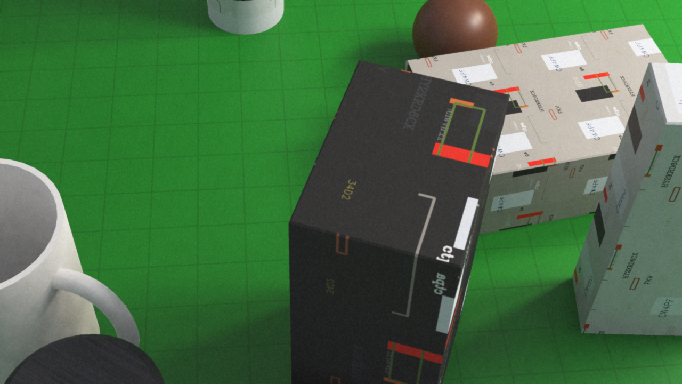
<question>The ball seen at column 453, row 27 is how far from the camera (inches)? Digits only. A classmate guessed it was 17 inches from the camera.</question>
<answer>25.2</answer>
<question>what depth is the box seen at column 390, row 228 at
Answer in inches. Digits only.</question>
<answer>15</answer>
